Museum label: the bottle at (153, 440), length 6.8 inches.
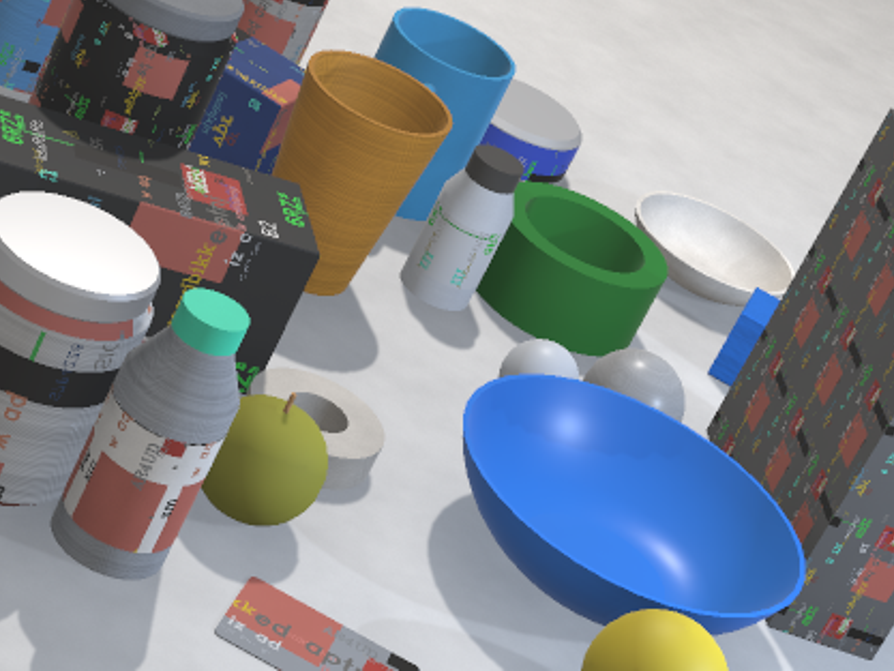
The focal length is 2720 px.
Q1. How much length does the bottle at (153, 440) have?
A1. According to the information above, 6.8 inches.

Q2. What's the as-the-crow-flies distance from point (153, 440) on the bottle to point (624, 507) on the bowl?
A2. 17.6 inches

